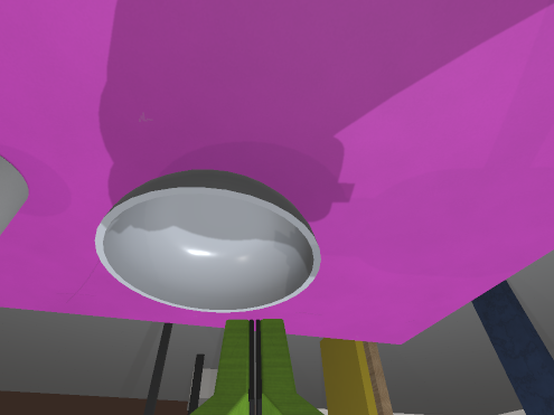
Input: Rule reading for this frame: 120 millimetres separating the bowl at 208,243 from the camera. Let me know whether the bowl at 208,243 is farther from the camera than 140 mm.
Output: No
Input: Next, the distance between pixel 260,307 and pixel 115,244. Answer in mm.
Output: 57
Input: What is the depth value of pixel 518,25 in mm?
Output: 70
